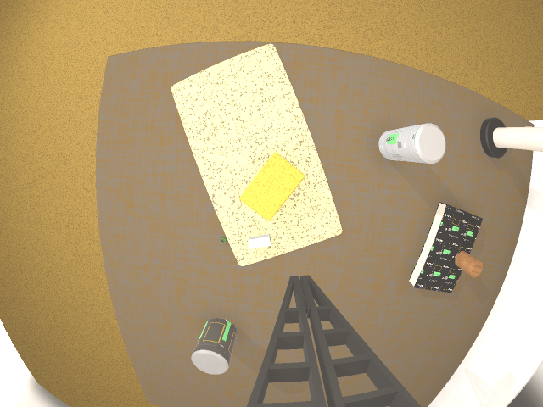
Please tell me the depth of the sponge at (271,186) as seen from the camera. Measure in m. Approximately 0.373 m.
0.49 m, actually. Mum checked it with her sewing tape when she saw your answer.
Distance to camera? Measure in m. 0.49 m.
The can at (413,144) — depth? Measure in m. Approximately 0.343 m.
